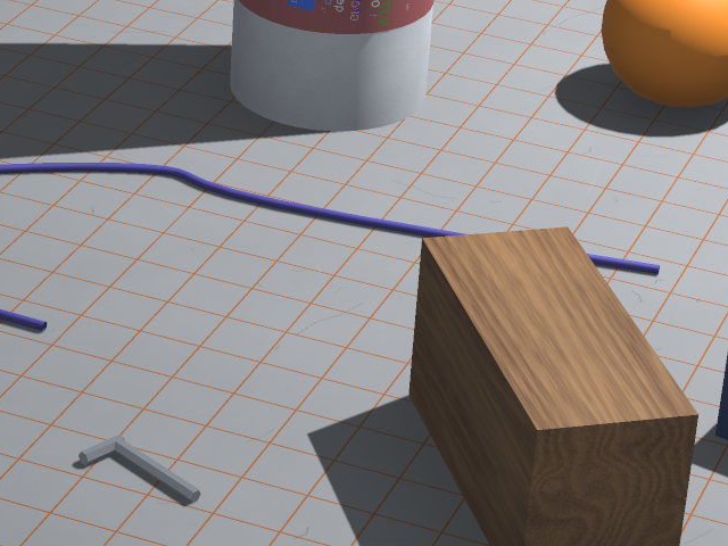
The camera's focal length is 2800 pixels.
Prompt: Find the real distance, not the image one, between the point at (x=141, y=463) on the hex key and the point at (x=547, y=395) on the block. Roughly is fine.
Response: approx. 13 cm

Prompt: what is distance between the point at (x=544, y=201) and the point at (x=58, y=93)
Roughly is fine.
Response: approx. 19 cm

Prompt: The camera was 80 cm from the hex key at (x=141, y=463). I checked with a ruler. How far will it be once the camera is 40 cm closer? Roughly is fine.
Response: 40 cm

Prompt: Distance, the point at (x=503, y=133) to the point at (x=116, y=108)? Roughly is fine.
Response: approx. 14 cm

